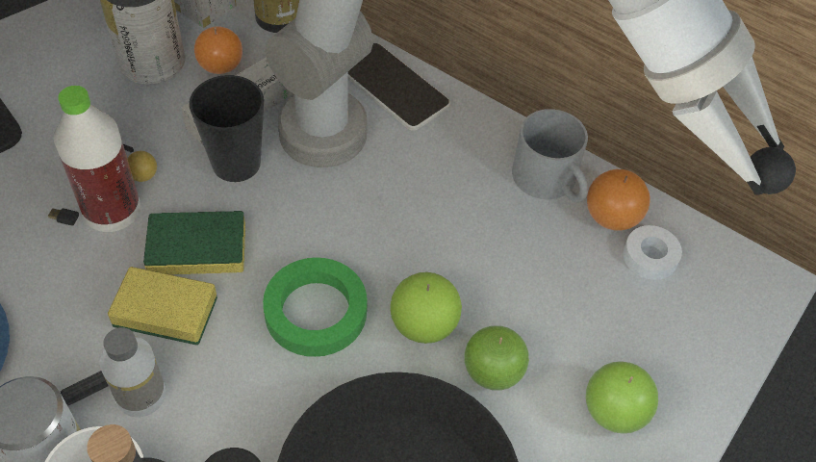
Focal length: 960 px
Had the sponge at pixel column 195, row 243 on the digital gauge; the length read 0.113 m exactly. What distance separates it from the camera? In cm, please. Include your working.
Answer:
Physical size = 11.3 cm (your figure)
Endpoints: (145, 244), (245, 241)
Apparent size = sqrt((245 - 145)**2 + (244 - 241)**2) = 100 px
Depth = focal length * physical size / apparent size = 960 * 11.3 / 100 = 108.5 cm
